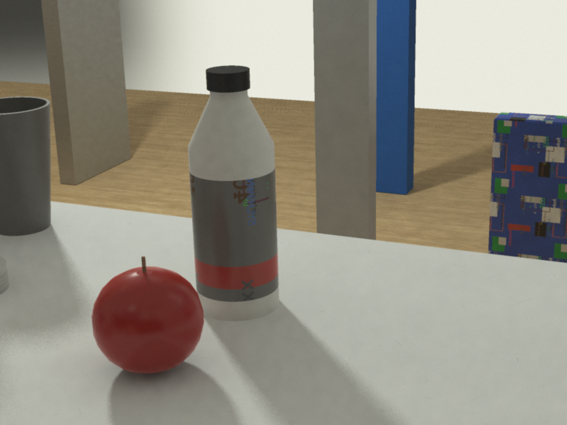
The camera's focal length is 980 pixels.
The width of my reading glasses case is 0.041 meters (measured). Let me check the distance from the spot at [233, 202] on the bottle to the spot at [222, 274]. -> 0.054 meters.
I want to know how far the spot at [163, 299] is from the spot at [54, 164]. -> 3.995 meters.
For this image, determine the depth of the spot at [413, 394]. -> 0.59 meters.
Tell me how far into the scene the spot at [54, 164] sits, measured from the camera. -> 4.462 meters.
